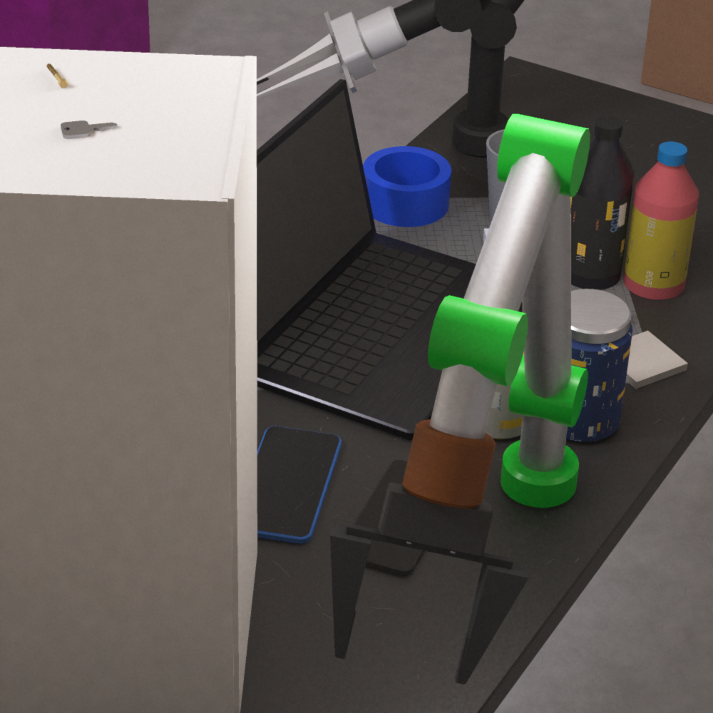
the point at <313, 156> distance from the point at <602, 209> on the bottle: 0.3 m.
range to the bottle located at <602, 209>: 2.1 m.
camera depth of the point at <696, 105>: 4.2 m.
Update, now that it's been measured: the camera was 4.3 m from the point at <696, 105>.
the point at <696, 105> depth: 4.3 m.
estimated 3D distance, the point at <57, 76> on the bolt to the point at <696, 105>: 3 m.
